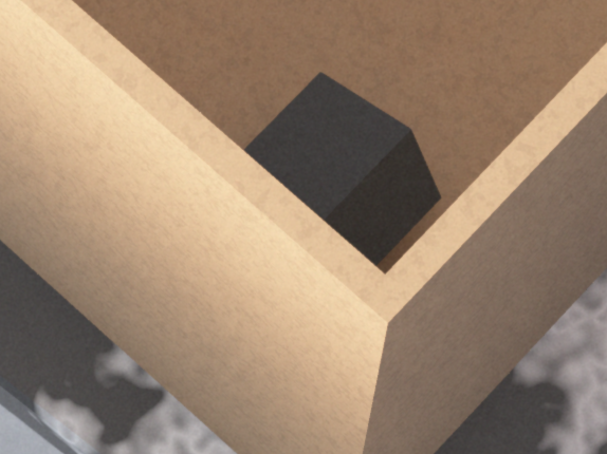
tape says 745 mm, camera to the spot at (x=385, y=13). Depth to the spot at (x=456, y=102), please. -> 738 mm.
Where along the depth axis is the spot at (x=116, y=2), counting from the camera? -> 744 mm.
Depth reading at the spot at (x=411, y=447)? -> 672 mm.
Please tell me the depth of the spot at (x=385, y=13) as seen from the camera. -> 745 mm.
